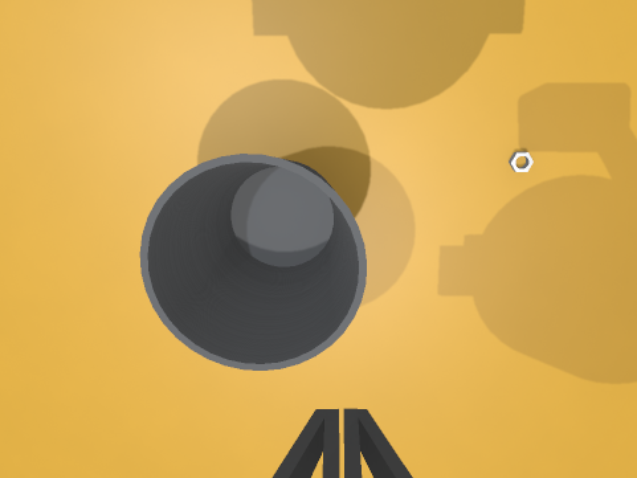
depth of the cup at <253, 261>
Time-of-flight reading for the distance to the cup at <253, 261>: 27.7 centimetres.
27.7 centimetres
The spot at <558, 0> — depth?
about 23.9 centimetres
